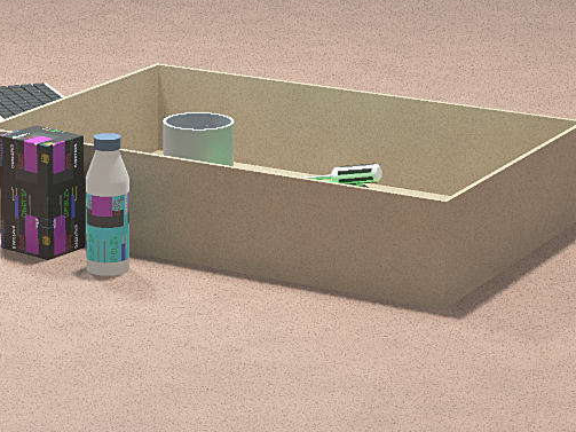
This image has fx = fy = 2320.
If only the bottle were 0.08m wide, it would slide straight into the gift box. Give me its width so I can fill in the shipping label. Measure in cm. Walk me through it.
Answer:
Depth ≈ 257.2 cm
Edges: (86, 204), (128, 204)
Span in pixels = 128 - 86 = 42 px
Actual span = depth × span in pixels / focal length = 257.2 × 42 / 2320 = 4.7 cm
